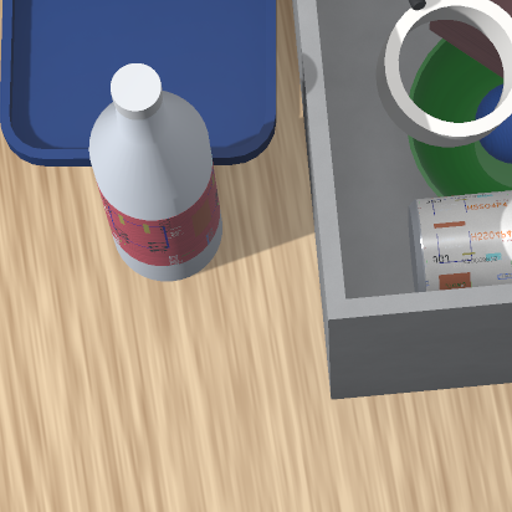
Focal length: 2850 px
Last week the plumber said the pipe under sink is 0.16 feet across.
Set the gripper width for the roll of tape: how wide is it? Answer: about 0.3 feet
